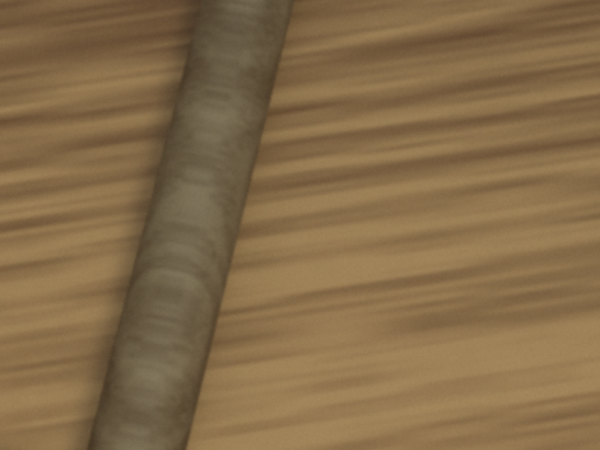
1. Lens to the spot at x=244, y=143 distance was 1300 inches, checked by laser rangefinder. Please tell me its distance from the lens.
It looks closer to 29.2 inches, so I'd double-check that 1300 inches.
